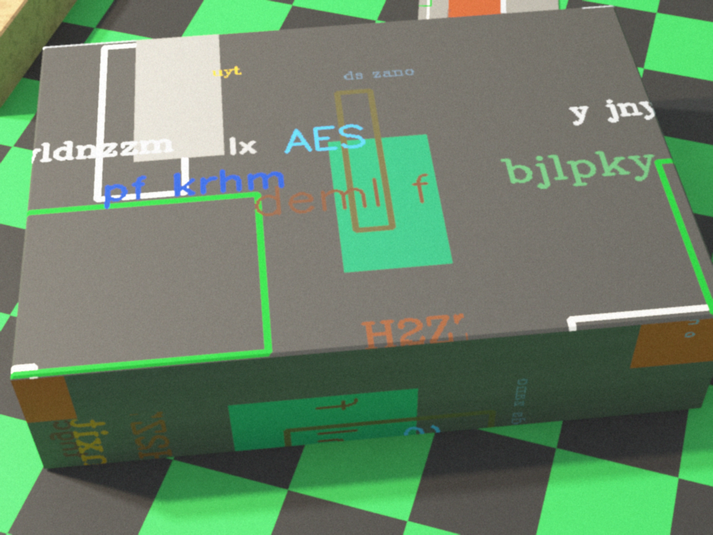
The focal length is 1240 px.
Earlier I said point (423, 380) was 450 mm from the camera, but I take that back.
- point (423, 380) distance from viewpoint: 333 mm
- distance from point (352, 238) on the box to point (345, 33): 90 mm
